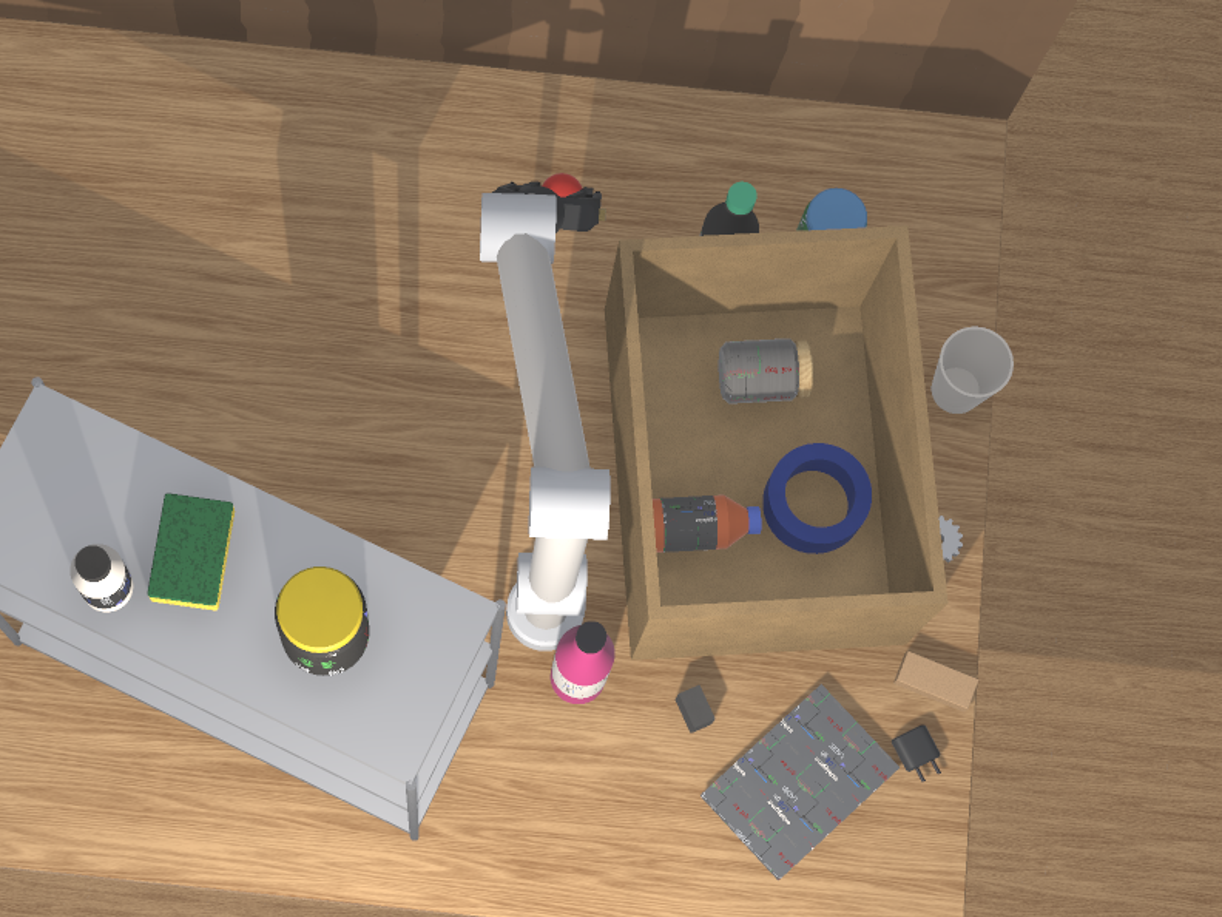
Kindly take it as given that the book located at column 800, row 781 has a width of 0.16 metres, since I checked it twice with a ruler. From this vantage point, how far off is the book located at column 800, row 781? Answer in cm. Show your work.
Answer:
Real size = 16.0 cm, as given
Endpoints: (761, 740), (838, 823)
Apparent size = √((838 − 761)² + (823 − 740)²) = 113 px
Focal length ≈ 2390 px
Distance from the camera = focal length × real size / apparent size = 2390 × 16.0 / 113 = 338.4 cm
